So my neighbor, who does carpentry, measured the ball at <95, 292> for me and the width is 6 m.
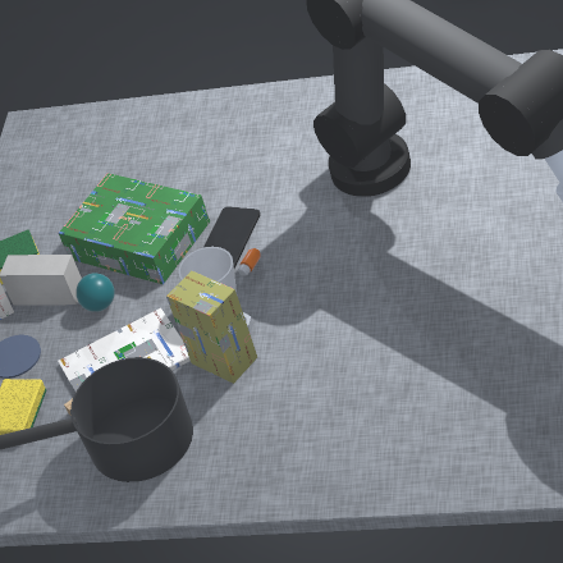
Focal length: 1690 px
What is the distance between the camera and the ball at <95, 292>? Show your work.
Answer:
6 m can't be right, so I'll go by the picture.
Actual size ≈ 6.3 cm
Endpoints: (76, 293), (114, 293)
Size in the image = 114 − 76 = 38 px
Depth = focal length × actual size ÷ size in the image = 1690 × 6.3 ÷ 38 = 280.2 cm
